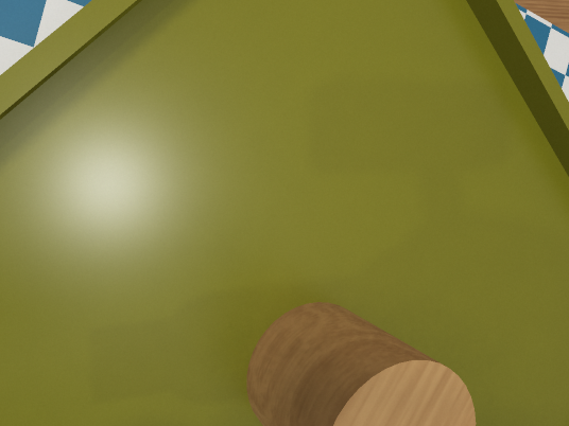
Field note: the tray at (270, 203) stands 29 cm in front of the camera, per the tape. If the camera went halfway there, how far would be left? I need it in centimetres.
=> 14.5 cm.
